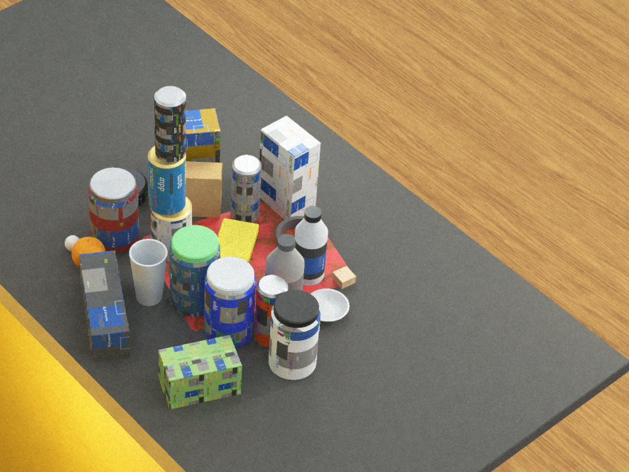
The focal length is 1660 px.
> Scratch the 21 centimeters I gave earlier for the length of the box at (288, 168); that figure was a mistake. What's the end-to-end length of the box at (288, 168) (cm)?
19
